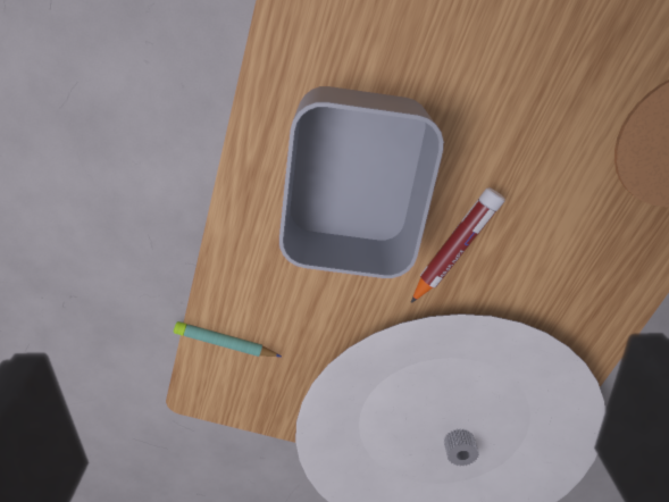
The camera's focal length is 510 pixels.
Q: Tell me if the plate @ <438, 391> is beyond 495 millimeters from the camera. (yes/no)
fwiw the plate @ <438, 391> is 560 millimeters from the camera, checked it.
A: Yes
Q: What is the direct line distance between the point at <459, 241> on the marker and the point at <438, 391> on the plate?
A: 190 millimeters
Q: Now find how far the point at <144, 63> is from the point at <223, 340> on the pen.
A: 274 millimeters
